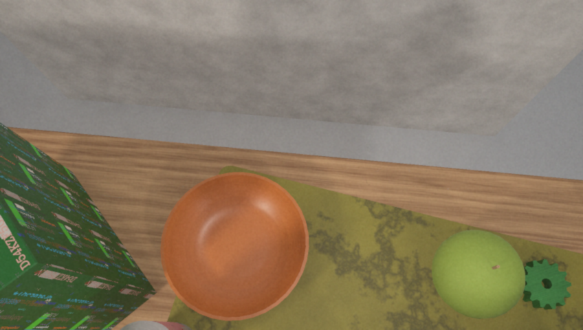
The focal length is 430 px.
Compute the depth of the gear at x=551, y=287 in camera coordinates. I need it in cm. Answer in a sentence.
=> That's 42 centimeters.
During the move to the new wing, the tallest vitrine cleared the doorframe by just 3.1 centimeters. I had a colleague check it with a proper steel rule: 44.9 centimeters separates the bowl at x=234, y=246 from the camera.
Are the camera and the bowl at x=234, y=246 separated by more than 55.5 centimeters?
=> no
